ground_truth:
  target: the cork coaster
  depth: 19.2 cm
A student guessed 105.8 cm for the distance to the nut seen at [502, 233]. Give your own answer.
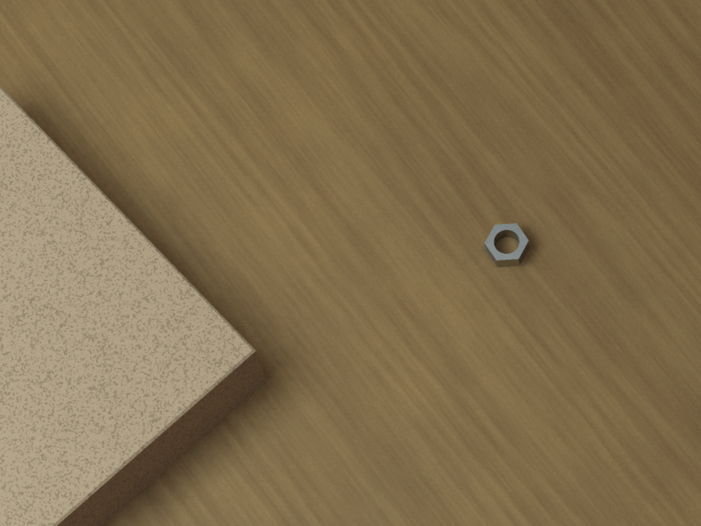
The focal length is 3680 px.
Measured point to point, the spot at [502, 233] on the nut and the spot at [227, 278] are 9.4 cm apart.
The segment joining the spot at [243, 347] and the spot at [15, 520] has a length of 9.2 cm.
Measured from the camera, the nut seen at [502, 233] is 123.1 cm away.
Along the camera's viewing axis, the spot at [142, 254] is 121 cm out.
